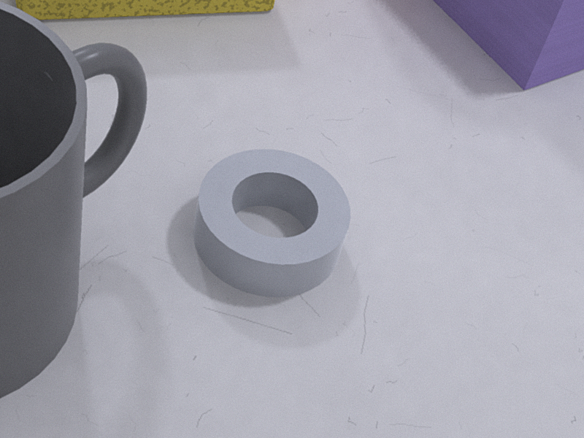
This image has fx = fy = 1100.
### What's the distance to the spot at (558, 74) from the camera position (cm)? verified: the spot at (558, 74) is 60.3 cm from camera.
60.3

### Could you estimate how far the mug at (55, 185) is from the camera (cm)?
35.7

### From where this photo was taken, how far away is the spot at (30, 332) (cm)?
40.2

